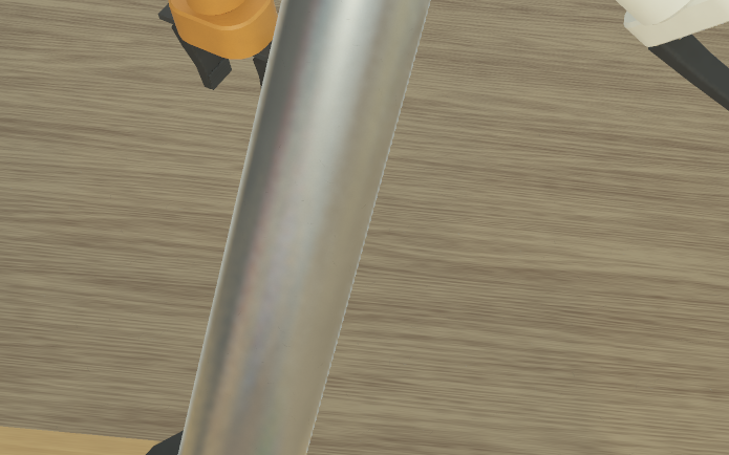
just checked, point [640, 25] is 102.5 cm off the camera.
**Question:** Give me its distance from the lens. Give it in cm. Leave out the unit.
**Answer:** 102.5

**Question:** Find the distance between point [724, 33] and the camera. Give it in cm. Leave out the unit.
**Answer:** 362.1

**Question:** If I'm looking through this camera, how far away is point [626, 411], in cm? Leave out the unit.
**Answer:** 248.6

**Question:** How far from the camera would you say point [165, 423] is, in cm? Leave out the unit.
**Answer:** 235.2

